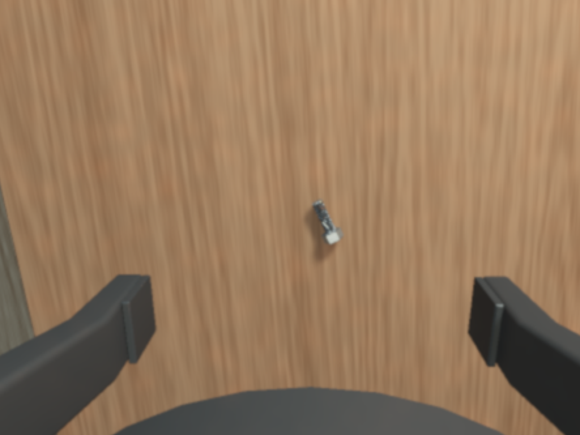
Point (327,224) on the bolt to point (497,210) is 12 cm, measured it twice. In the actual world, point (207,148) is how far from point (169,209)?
About 5.2 cm
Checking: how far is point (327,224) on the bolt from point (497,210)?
12 cm
